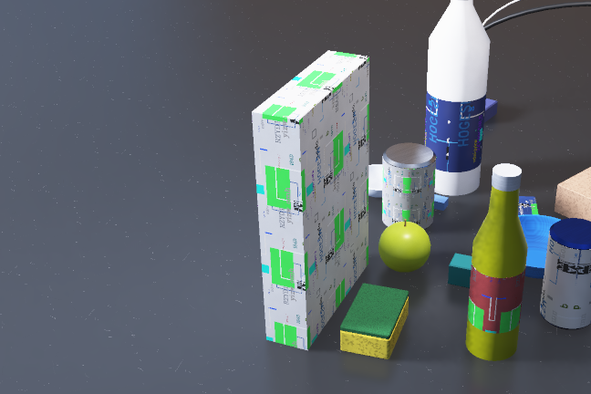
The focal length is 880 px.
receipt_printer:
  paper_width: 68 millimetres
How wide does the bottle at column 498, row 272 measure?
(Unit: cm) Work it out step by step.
Distance ~ 95.7 cm
Edge pixels: (471, 260), (526, 264)
Size in pixels = sqrt((526 - 471)**2 + (264 - 260)**2) = 55 px
True size = distance * size in pixels / focal length = 95.7 * 55 / 880 = 6.0 cm
